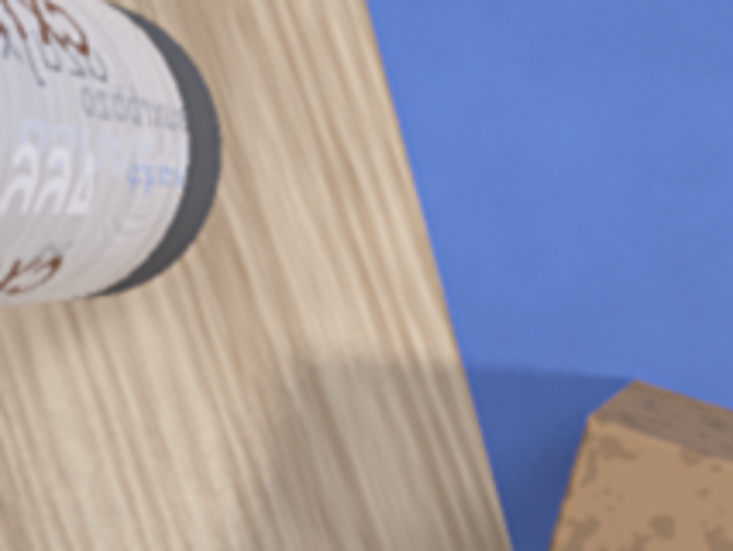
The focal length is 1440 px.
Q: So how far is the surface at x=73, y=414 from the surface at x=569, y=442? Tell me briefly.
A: Somewhere around 9.5 cm.
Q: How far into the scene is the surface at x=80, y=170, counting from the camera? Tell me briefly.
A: That's 22.3 cm.
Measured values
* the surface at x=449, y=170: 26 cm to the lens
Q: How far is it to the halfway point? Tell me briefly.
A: It works out to 13 cm.
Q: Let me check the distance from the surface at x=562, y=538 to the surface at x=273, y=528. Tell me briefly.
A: I get 8.8 cm.
